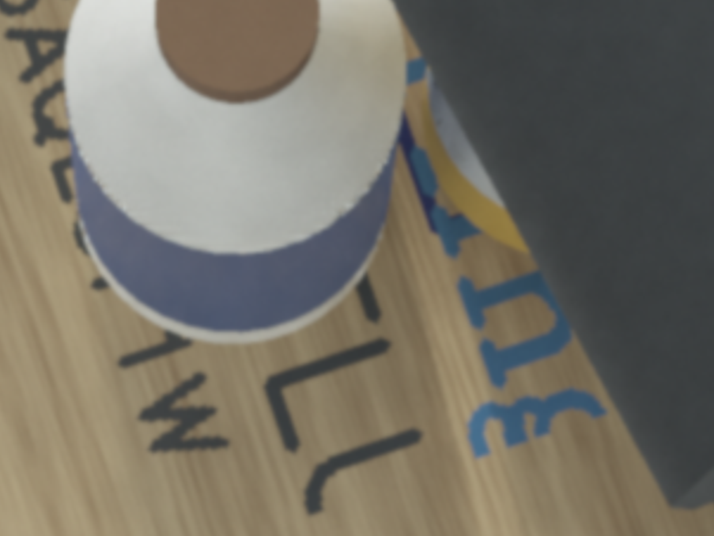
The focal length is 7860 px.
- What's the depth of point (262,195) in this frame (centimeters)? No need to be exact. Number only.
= 146
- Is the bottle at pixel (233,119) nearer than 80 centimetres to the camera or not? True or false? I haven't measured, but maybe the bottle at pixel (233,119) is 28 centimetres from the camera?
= false
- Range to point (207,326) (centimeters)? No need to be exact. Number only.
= 158
